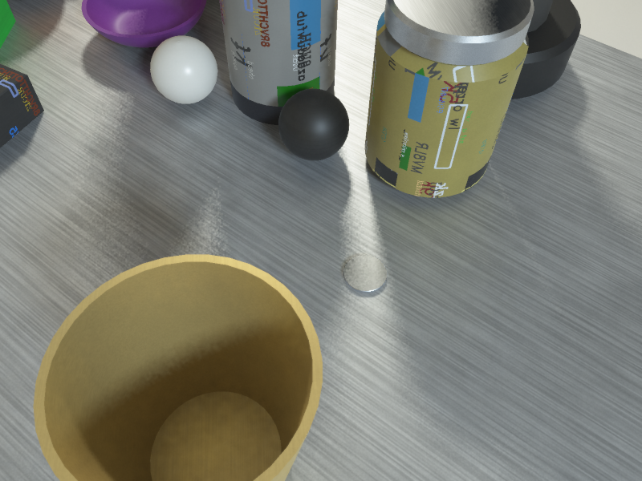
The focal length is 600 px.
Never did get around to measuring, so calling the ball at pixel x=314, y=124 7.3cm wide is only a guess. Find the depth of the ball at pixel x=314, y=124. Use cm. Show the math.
Real size ~ 3.8 cm
Endpoints: (278, 125), (348, 125)
Size in the image = 348 - 278 = 70 px
Distance = focal length * real size / size in the image = 600 * 3.8 / 70 = 32.6 cm
